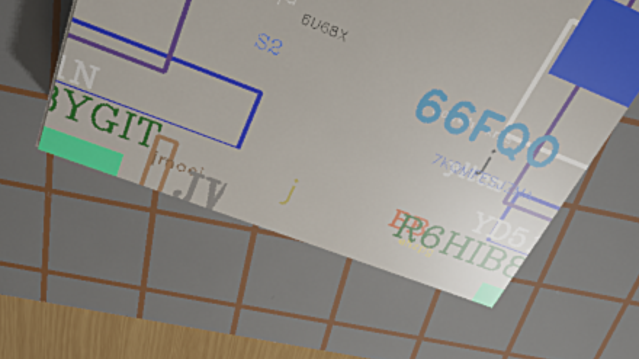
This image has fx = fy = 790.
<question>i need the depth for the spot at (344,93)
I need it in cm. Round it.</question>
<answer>20</answer>
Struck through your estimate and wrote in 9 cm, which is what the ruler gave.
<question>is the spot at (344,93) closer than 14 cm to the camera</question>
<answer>yes</answer>
